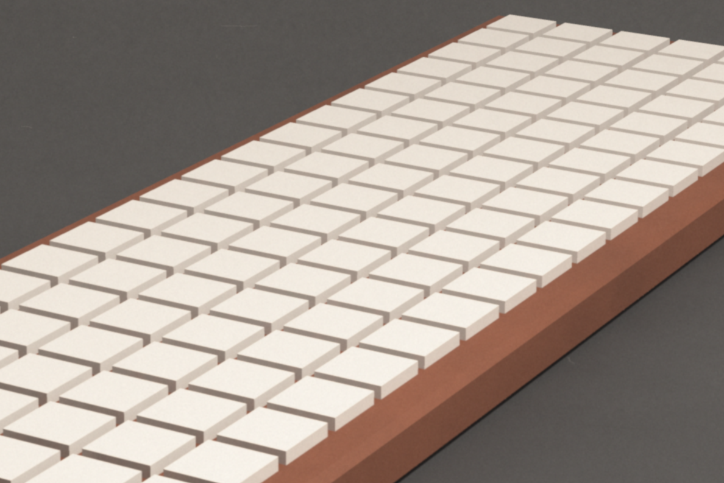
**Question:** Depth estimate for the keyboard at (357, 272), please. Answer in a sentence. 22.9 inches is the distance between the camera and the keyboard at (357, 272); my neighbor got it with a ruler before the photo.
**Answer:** You said it's 22.9 inches.

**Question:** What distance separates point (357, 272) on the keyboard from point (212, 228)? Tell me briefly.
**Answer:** 1.7 inches

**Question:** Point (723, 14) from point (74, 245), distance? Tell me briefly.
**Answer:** Straight line: 12.6 inches.

